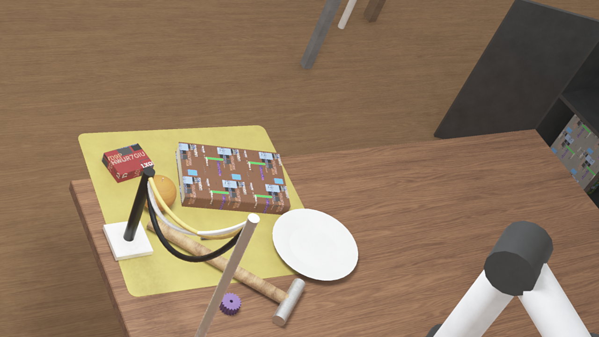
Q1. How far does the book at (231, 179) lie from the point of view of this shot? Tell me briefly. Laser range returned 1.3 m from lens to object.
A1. It's 1.3 m away.

